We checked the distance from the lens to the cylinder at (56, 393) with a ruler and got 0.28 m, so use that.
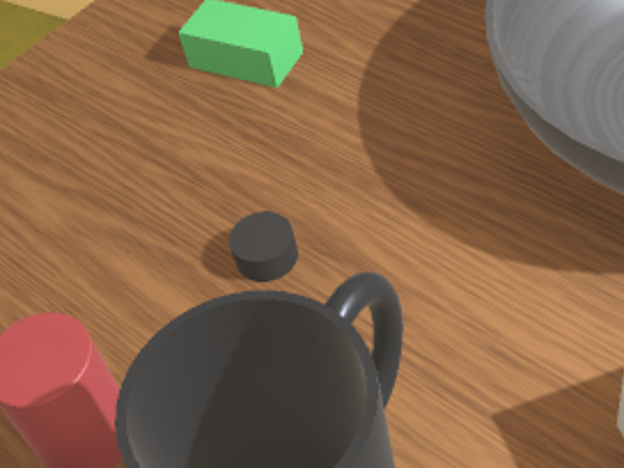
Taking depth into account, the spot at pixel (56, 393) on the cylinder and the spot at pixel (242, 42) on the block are 0.177 m apart.
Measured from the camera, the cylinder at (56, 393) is 0.28 m away.
